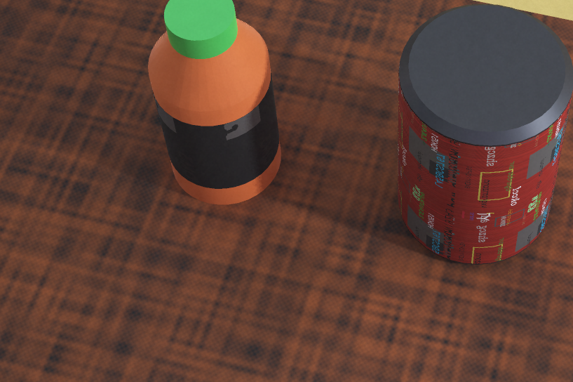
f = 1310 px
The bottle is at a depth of 57 cm.
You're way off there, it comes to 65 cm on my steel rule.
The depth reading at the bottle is 65 cm.
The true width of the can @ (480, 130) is 8.1 cm.
